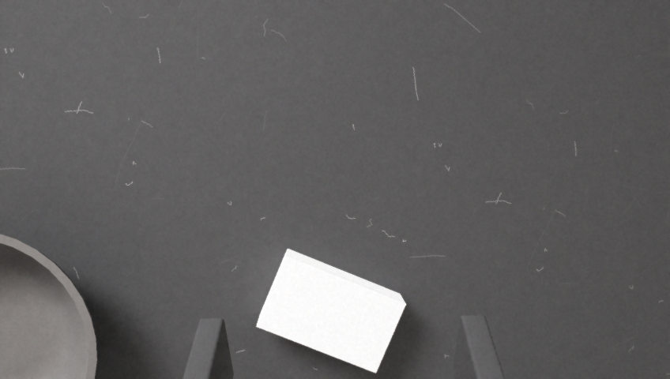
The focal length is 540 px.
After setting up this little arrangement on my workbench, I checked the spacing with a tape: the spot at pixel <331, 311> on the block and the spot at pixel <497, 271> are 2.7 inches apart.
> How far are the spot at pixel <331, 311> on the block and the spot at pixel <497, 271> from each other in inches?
2.7
